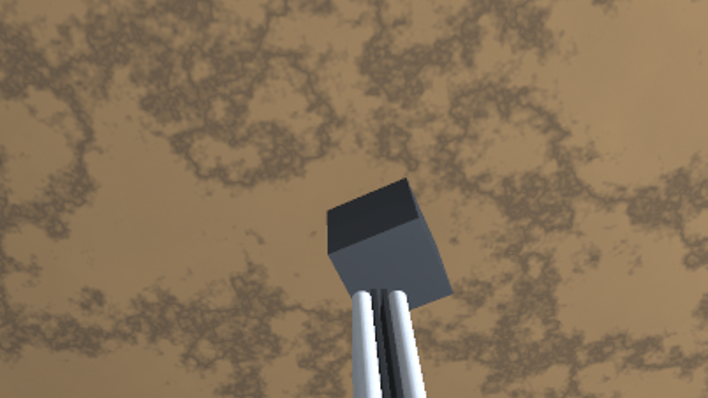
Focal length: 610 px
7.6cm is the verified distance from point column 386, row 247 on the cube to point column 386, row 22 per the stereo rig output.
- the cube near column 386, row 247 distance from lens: 20.5cm.
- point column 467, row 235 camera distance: 24.2cm.
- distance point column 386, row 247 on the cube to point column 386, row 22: 7.6cm.
